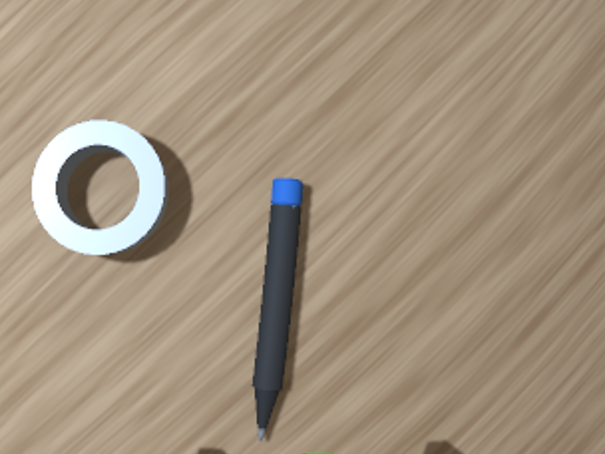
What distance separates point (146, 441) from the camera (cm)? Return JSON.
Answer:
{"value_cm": 24.5}
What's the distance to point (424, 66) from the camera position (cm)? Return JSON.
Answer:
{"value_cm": 26.5}
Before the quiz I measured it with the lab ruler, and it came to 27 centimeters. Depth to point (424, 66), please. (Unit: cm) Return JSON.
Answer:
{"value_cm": 27}
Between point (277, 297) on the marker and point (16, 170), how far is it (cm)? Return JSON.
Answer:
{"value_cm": 12}
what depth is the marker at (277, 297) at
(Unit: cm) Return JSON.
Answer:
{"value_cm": 24.6}
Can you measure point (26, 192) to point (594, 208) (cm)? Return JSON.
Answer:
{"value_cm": 25.1}
